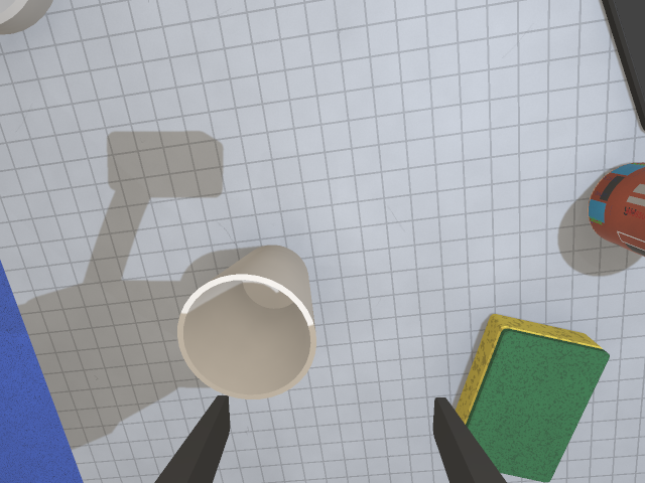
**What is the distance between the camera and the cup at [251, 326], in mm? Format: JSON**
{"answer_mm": 265}

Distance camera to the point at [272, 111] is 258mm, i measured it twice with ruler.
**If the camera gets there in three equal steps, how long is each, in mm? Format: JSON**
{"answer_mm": 86}

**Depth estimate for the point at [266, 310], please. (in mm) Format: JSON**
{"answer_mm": 289}

